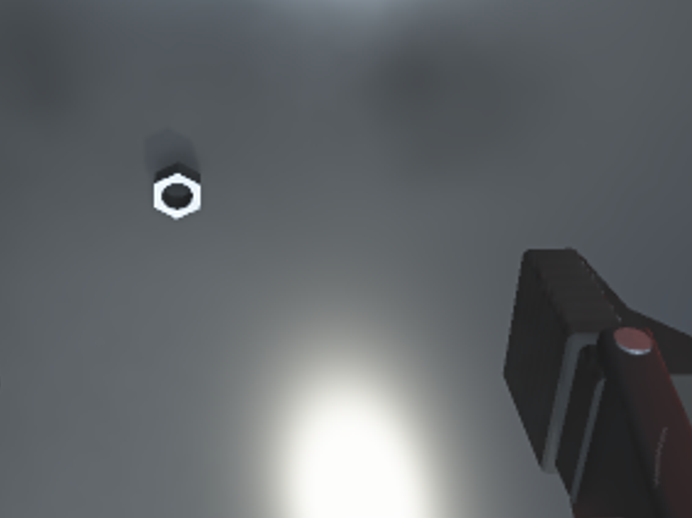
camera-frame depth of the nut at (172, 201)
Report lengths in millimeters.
175 millimeters

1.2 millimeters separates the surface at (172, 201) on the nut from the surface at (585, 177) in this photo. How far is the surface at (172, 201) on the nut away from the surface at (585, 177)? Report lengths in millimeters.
It looks closer to 91 millimeters, so I'd double-check that 1.2 millimeters.

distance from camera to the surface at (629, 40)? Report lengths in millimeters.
171 millimeters

